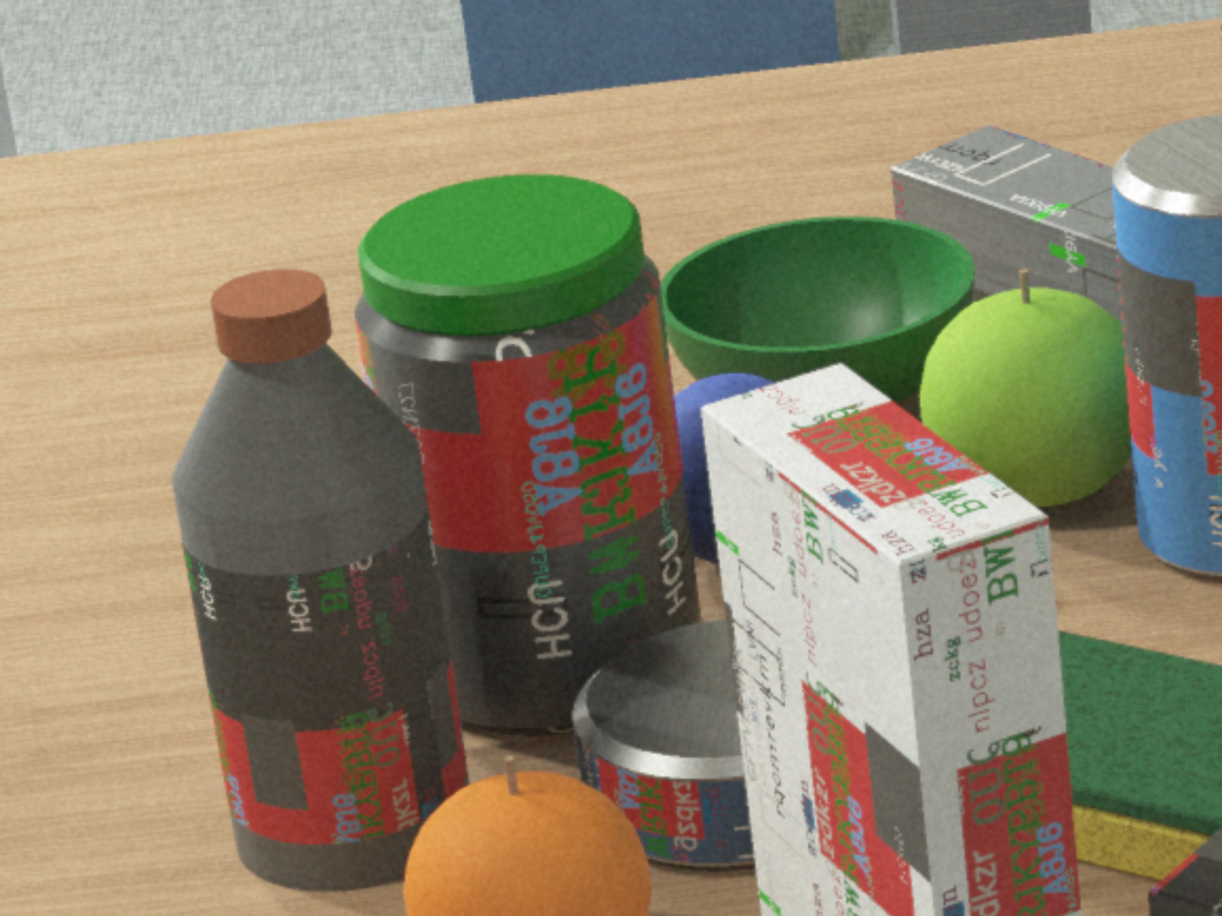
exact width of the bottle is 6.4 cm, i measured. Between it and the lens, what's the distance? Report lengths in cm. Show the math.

True size ≈ 6.4 cm (given)
Opposite edges: (193, 599), (434, 559)
Apparent size = √((434 - 193)² + (599 - 559)²) = 244 px
Focal length ≈ 5020 px
Depth = focal length × true size / apparent size = 5020 × 6.4 / 244 = 131.7 cm
